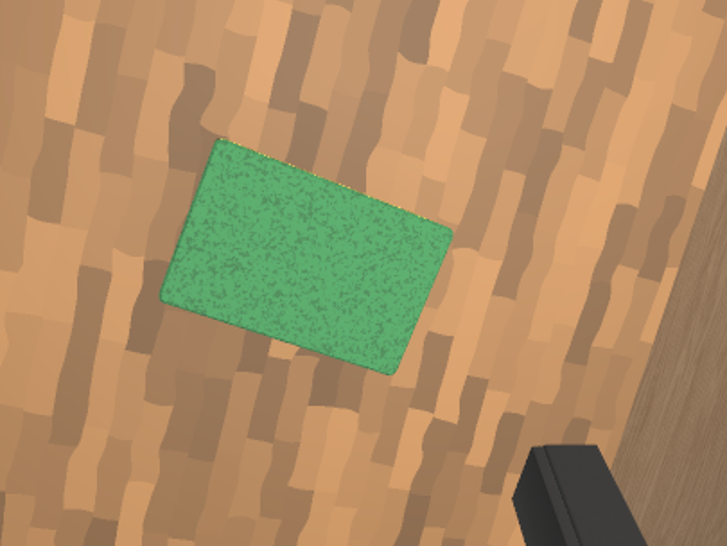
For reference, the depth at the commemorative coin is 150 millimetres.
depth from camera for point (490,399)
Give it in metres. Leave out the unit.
0.29
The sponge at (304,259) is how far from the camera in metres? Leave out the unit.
0.21
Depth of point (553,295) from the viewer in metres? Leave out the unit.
0.285
